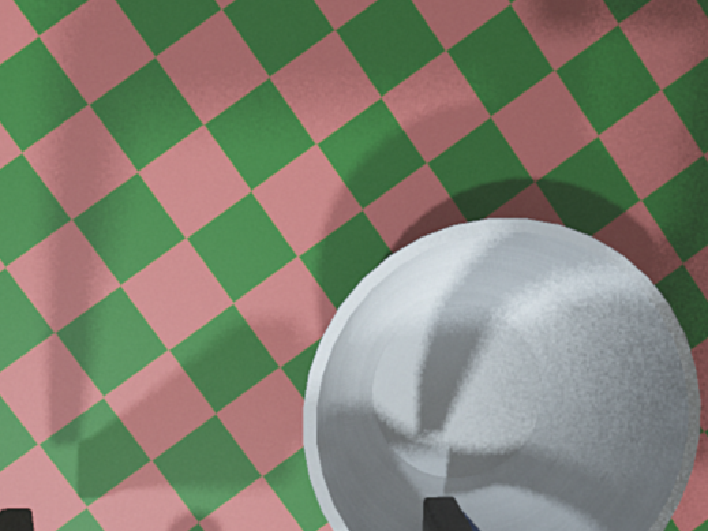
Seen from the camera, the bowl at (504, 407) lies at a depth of 7 inches.
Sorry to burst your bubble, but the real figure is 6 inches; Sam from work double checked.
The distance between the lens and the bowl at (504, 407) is 6 inches.
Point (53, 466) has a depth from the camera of 5 inches.
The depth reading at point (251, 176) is 6 inches.
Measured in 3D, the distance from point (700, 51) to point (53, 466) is 8 inches.
